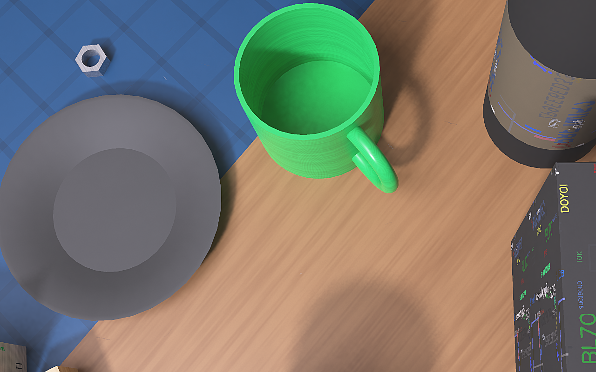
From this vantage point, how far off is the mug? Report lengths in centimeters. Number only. 57.1
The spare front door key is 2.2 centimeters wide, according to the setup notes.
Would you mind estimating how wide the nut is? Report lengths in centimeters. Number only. 2
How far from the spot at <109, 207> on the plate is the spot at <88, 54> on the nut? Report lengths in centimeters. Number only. 11.1
